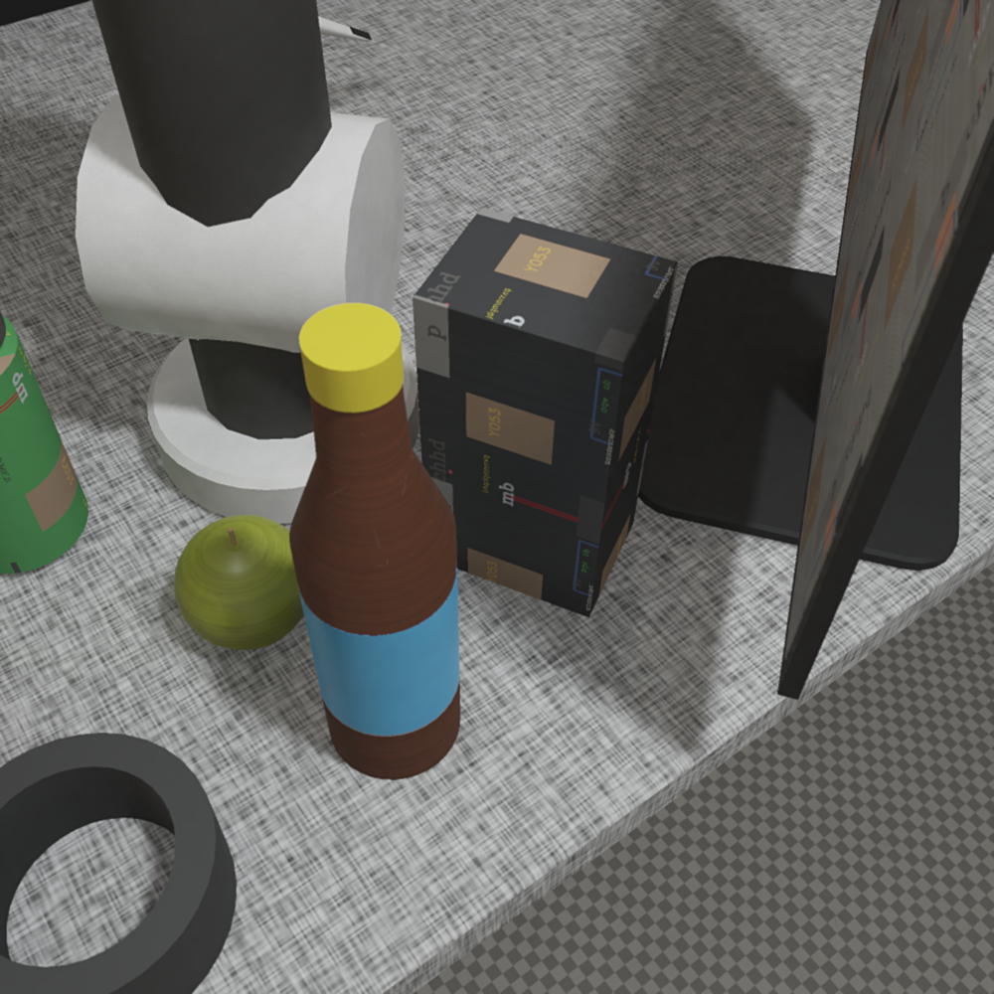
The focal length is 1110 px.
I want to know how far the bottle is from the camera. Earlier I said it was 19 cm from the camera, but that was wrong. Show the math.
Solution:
Actual span ≈ 5.8 cm
Endpoints: (289, 544), (455, 538)
Span in pixels = √((455 - 289)² + (544 - 538)²) = 166 px
Distance = focal length × actual span / span in pixels = 1110 × 5.8 / 166 = 38.8 cm
